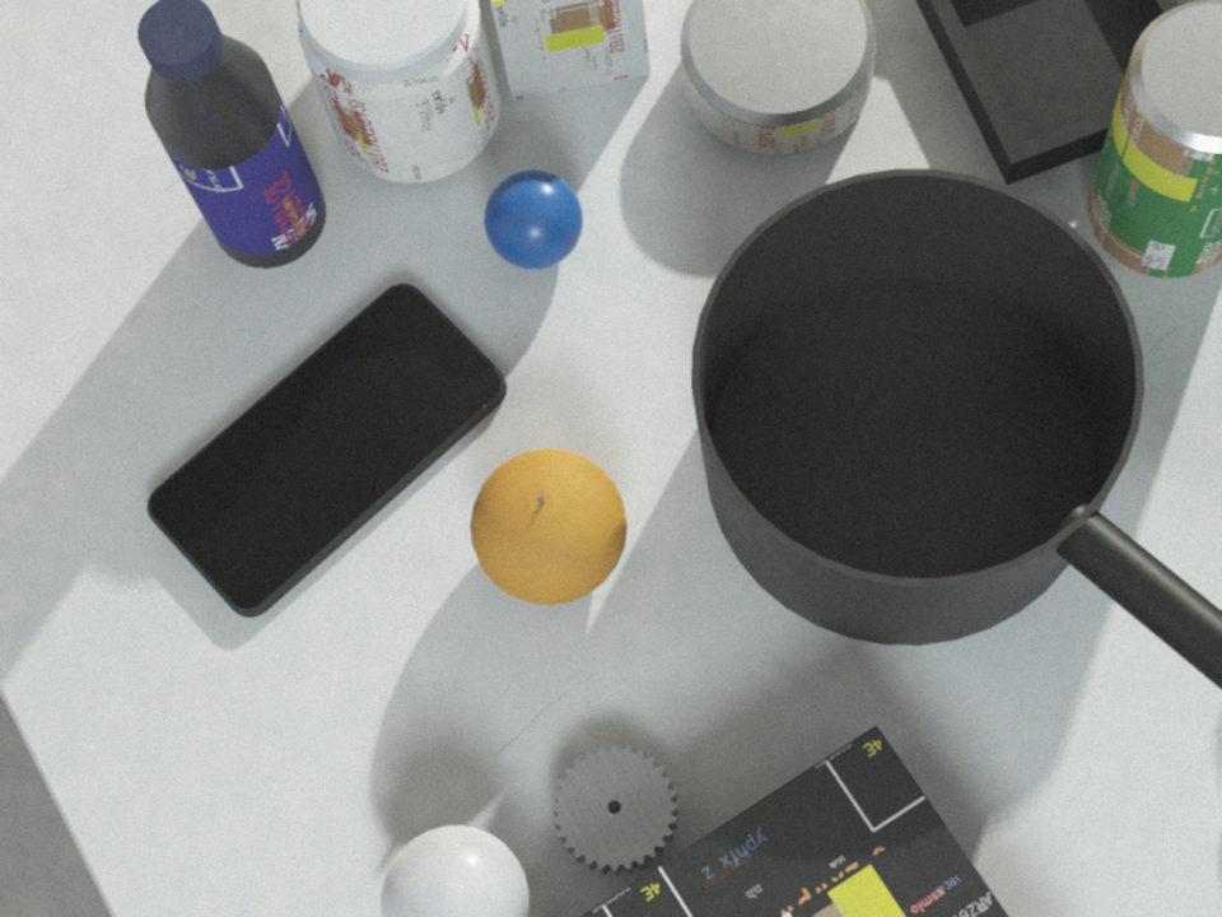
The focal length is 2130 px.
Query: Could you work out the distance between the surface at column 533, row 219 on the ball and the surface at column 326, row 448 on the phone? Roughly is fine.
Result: 13 cm.
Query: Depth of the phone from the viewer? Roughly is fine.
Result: 90 cm.
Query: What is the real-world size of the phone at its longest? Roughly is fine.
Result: 15 cm.
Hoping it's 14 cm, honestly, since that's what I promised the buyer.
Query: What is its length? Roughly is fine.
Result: 15 cm.
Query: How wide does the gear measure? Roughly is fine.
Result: 5 cm.
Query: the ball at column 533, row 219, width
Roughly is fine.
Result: 4 cm.
